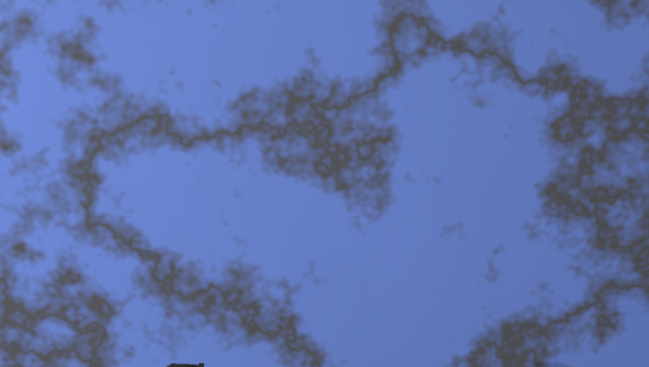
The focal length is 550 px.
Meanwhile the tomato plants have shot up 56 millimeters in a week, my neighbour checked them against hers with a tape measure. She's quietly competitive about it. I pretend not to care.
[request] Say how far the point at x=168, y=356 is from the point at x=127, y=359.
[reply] 17 millimeters
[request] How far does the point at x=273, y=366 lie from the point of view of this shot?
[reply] 235 millimeters
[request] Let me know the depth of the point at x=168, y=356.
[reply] 230 millimeters
